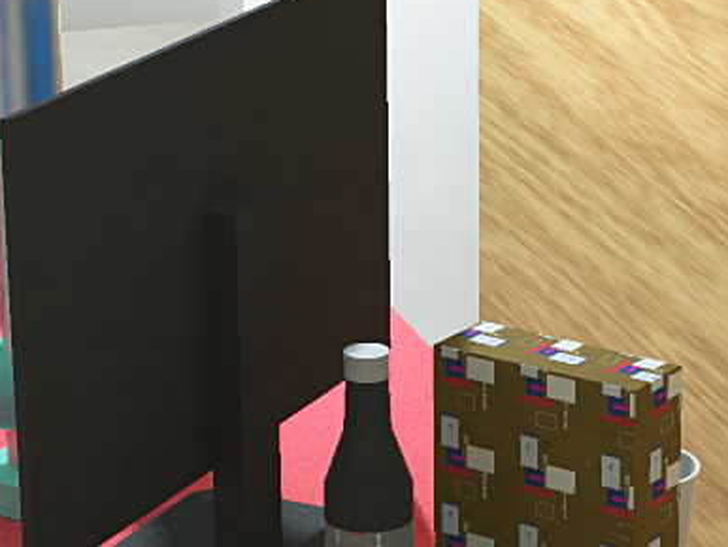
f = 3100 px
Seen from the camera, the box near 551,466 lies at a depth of 6.8 feet.
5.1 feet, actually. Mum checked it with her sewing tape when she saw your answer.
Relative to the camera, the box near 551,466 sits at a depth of 5.1 feet.
